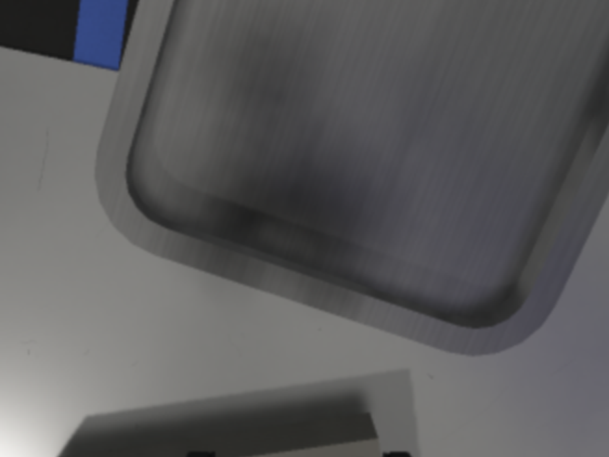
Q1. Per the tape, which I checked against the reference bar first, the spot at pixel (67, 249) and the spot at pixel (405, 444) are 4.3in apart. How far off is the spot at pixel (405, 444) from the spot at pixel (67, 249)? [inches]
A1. 4.3in.

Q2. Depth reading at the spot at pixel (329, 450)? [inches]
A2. 7.6in.

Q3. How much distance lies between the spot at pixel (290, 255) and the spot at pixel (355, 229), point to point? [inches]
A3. 0.7in.

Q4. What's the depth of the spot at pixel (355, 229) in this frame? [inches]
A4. 7.6in.

